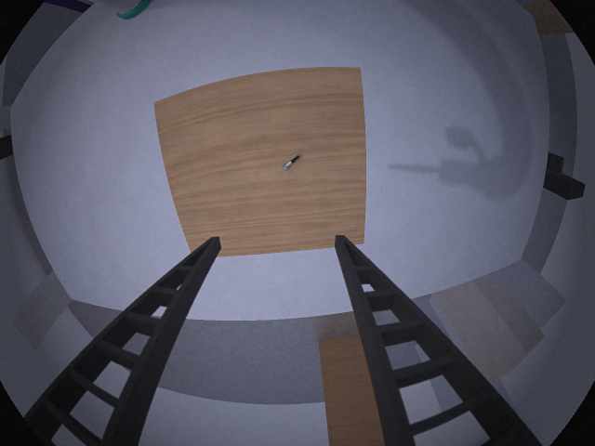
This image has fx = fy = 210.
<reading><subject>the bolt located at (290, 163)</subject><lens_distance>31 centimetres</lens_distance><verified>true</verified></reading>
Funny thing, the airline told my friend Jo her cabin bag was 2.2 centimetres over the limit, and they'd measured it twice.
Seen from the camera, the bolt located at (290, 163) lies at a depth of 31 centimetres.
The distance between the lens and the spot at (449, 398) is 132 centimetres.
